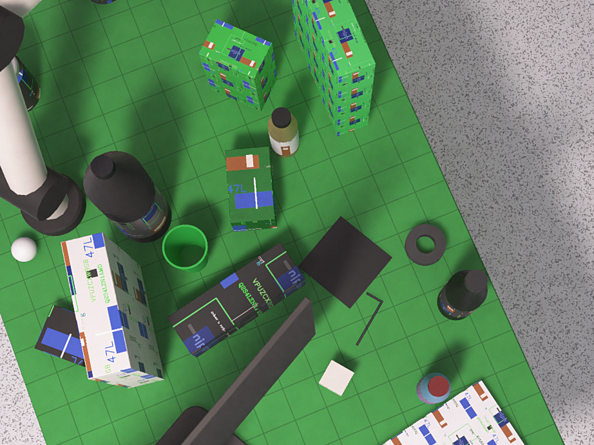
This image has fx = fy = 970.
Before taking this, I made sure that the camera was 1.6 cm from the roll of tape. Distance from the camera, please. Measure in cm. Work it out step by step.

1.6 cm can't be right, so I'll go by the picture.
True size ≈ 6.7 cm
Opposite edges: (404, 245), (446, 245)
Apparent size = 446 − 404 = 42 px
Distance from the camera = focal length × true size / apparent size = 970 × 6.7 / 42 = 154.7 cm
